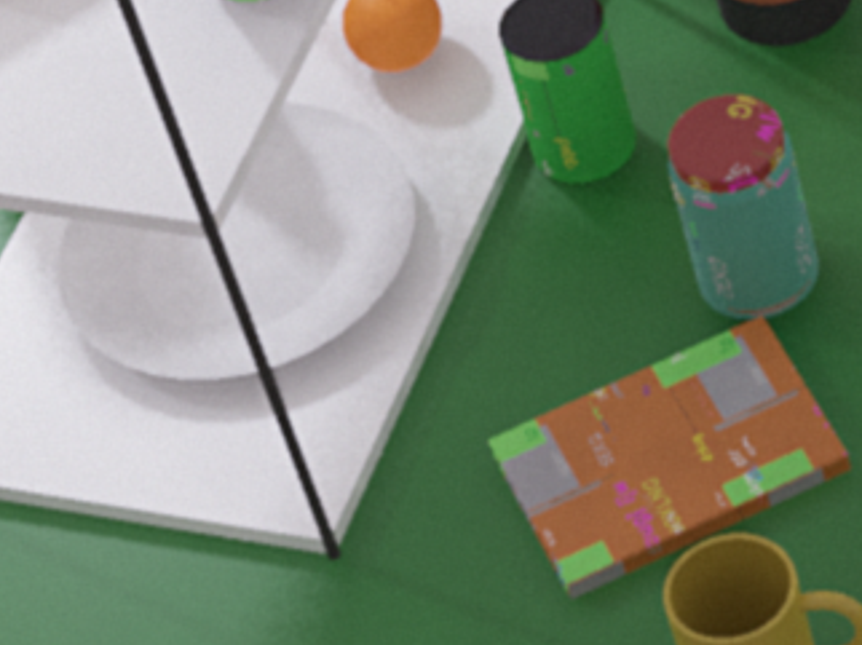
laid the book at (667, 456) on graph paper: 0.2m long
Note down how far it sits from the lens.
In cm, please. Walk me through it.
Real size = 20.0 cm, as given
Edge pixels: (532, 519), (806, 391)
Apparent size = √((806 - 532)² + (519 - 391)²) = 302 px
Focal length ≈ 4590 px
Depth = focal length · real size / apparent size = 4590 · 20.0 / 302 = 304.0 cm
